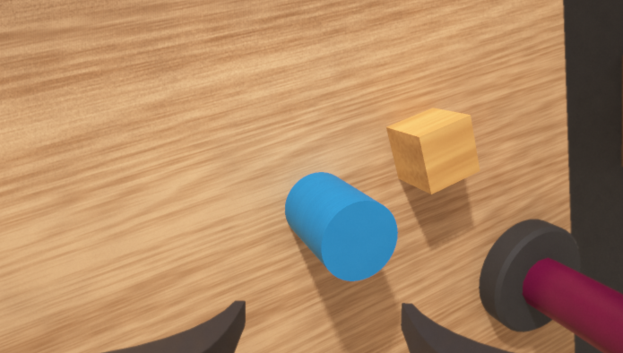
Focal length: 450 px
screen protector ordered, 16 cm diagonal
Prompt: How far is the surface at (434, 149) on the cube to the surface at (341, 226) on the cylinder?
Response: About 7.7 cm, straight-line.

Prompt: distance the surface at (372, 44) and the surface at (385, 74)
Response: The distance is about 2 cm.

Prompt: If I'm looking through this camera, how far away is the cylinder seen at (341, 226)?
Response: 21.9 cm or so.

